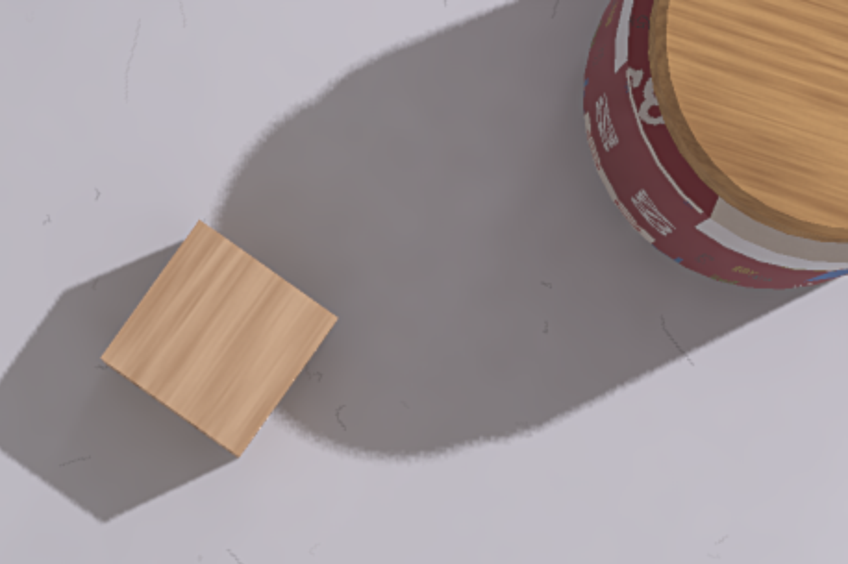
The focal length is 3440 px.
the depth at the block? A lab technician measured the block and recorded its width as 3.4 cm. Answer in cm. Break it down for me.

Real size: about 3.4 cm (from the question)
Endpoints: (150, 290), (288, 388)
Size in the image = sqrt((288 - 150)^2 + (388 - 290)^2) = 169 px
Distance = focal length * real size / size in the image = 3440 * 3.4 / 169 = 69.2 cm
